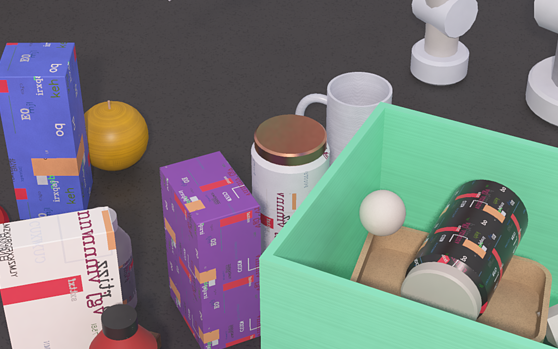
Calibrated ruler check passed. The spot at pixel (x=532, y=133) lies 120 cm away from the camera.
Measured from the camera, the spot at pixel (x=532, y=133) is 120 cm away.
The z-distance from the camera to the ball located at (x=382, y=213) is 90 cm.
